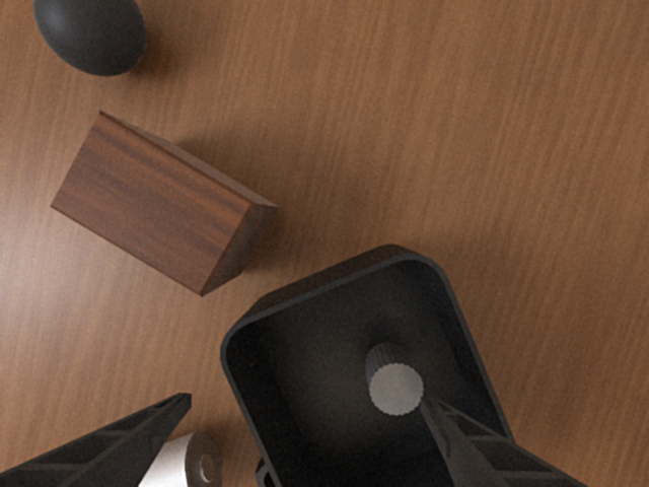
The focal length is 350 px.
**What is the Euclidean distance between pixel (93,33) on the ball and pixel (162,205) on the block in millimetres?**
About 76 mm.

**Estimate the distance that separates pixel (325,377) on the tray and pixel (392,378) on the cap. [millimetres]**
About 40 mm.

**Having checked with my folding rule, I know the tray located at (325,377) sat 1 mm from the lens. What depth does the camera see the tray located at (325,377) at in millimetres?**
I think there's been a mix-up: it looks like 174 mm, not 1 mm.

